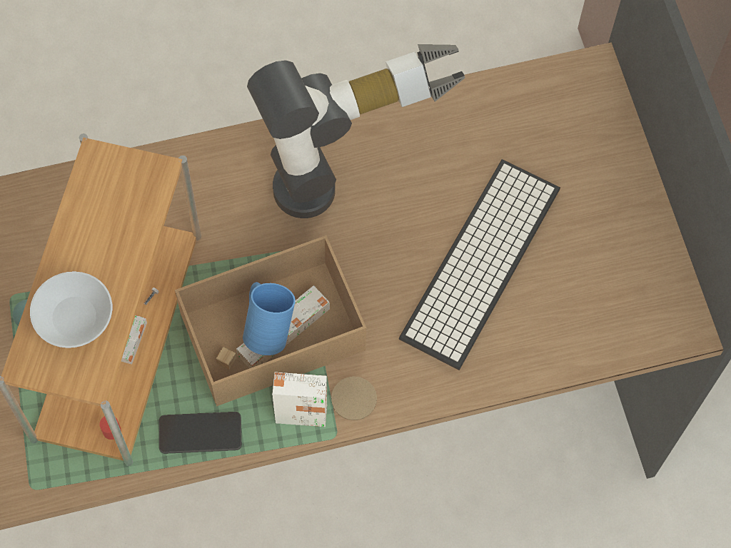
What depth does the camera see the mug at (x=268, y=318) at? 2.94 metres
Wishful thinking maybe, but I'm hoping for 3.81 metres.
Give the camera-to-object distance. 2.94 metres
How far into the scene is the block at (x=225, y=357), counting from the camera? 3.05 metres
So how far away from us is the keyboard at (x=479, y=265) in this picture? 3.15 metres
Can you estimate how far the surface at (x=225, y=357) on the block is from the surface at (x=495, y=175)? 0.65 metres
